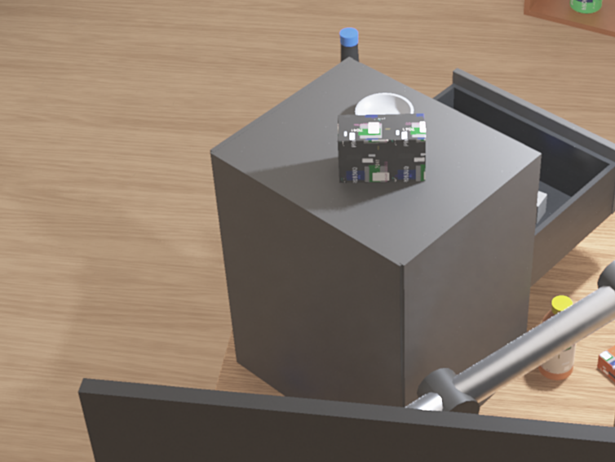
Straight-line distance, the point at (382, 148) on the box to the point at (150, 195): 169 centimetres.
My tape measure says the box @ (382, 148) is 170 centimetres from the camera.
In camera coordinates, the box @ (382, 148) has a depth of 170 centimetres.
